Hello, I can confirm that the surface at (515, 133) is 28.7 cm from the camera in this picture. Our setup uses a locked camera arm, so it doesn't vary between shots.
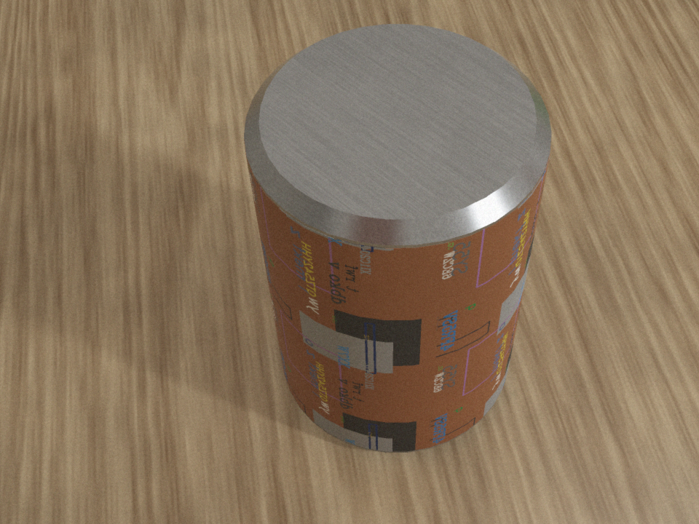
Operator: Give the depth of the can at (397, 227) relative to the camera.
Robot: 26.8 cm
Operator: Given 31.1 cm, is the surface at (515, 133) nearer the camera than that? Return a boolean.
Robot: true
